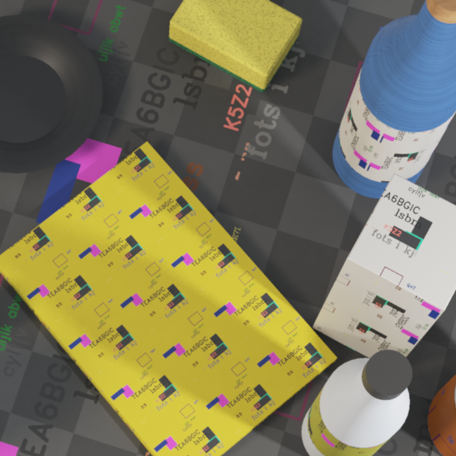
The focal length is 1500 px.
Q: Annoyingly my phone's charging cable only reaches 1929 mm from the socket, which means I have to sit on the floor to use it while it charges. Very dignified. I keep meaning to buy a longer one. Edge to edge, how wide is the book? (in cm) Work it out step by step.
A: Depth ≈ 119.6 cm
Edges: (86, 375), (240, 247)
Span in pixels = √((240 - 86)² + (375 - 247)²) = 200 px
Actual span = depth · span in pixels / focal length = 119.6 · 200 / 1500 = 15.9 cm
